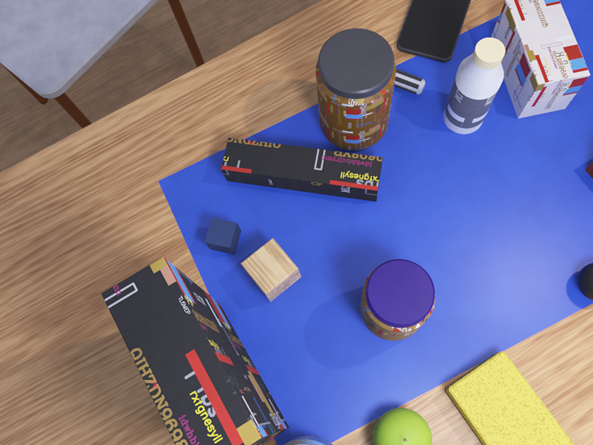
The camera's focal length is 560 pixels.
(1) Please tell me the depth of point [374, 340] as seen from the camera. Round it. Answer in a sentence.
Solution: It's about 64 centimetres away.
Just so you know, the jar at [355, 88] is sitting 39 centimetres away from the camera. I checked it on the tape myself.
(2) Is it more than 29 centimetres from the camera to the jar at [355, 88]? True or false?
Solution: True.
